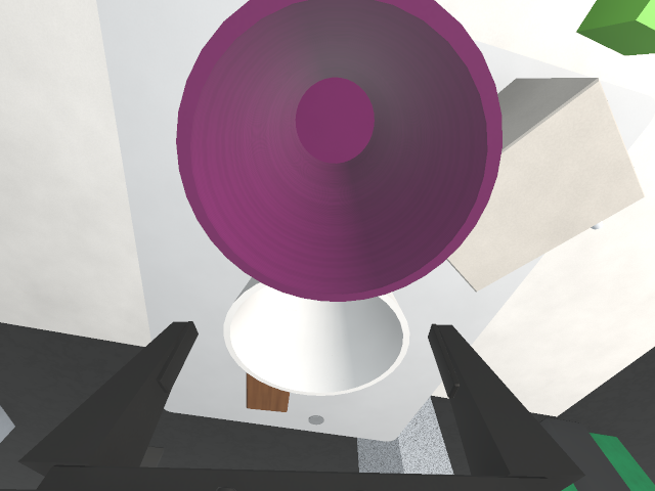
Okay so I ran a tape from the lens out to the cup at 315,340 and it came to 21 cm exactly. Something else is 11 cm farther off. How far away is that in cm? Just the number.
32

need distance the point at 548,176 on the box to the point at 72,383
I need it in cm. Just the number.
247

